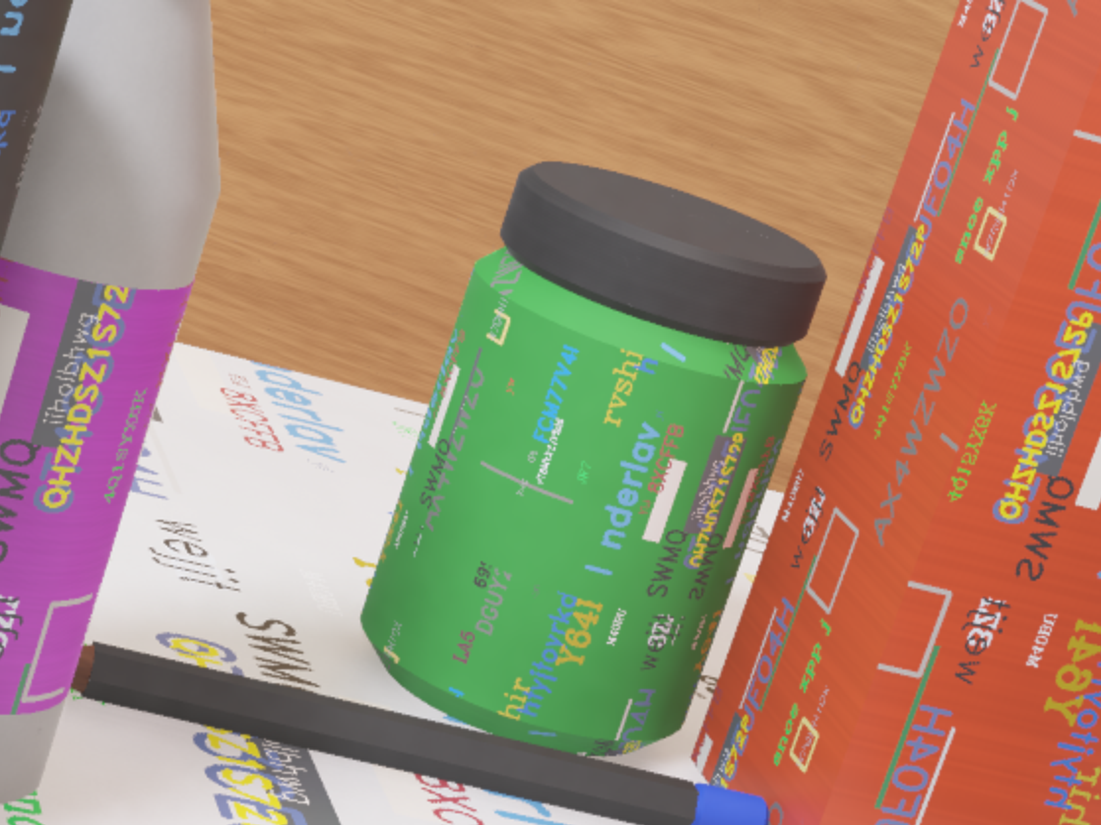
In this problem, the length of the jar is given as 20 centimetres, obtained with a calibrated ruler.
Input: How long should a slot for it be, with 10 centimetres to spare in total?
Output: 30 centimetres.
